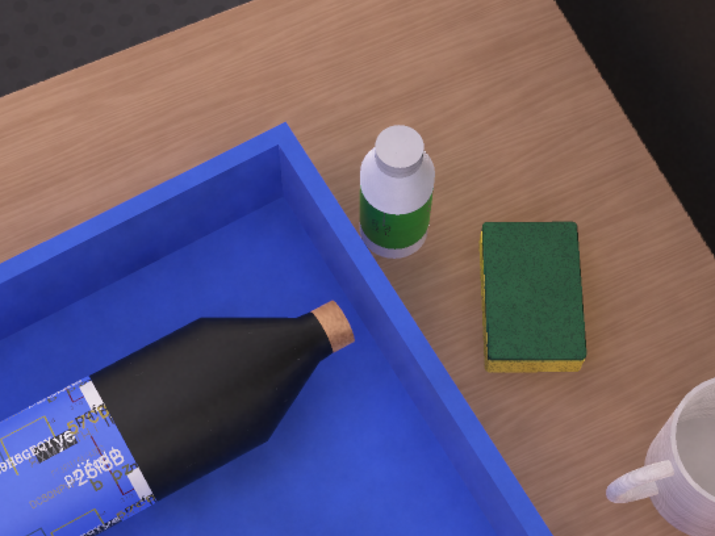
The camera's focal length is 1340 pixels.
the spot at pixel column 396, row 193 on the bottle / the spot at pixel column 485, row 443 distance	17 centimetres.
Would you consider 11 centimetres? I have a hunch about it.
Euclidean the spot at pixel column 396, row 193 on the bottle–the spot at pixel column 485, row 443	17 centimetres.
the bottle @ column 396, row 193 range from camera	85 centimetres.
